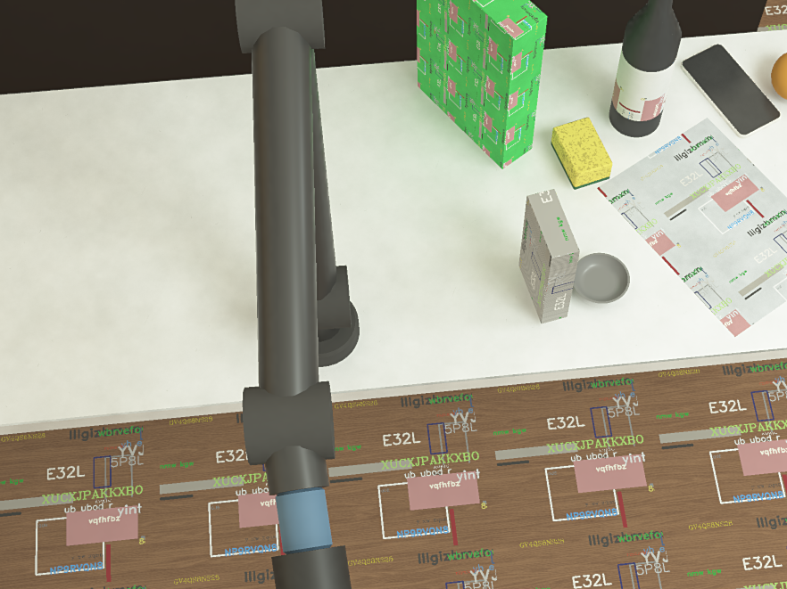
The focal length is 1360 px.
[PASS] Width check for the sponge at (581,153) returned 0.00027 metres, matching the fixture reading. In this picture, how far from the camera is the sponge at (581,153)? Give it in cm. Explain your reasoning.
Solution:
0.00027 metres can't be right, so I'll go by the picture.
Real size: about 6.5 cm
Endpoints: (560, 163), (601, 143)
Size in the image = sqrt((601 - 560)^2 + (163 - 143)^2) = 46 px
Depth = focal length * real size / size in the image = 1360 * 6.5 / 46 = 192.2 cm
